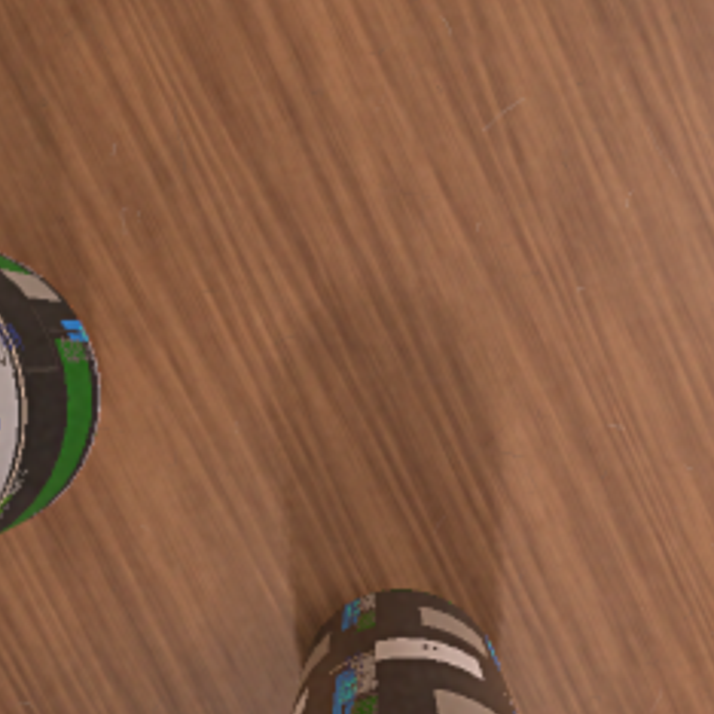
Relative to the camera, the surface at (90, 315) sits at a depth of 30.4 cm.
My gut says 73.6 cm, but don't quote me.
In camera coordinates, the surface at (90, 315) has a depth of 30.4 cm.
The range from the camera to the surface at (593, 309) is 30.2 cm.
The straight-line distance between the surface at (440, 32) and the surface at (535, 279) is 6.5 cm.
